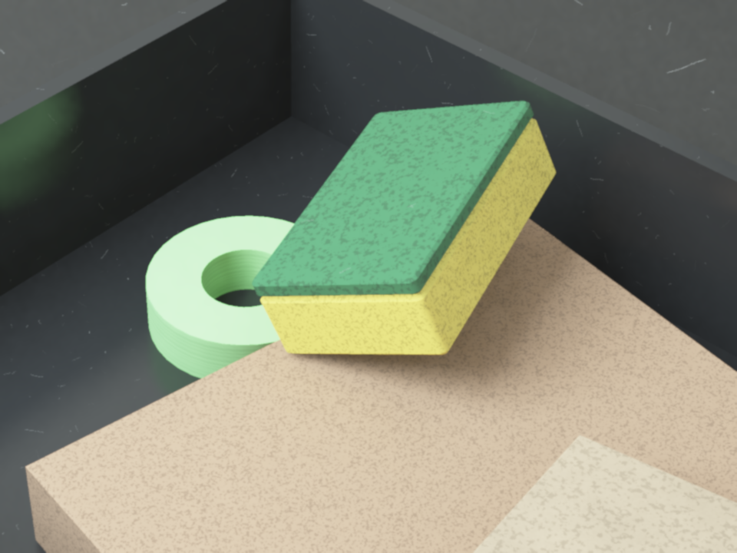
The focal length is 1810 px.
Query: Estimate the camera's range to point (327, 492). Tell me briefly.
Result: Around 54.7 cm.
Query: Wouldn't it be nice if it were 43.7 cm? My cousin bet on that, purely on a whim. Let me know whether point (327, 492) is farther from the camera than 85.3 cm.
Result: no
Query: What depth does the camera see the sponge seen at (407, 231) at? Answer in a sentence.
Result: Its depth is about 56.7 cm.
